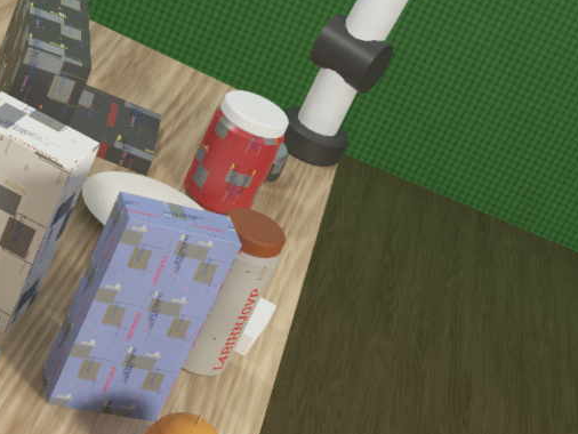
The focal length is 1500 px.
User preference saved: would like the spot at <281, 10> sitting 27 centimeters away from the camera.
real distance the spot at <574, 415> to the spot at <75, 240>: 228.9 centimeters
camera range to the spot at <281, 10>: 403.1 centimeters
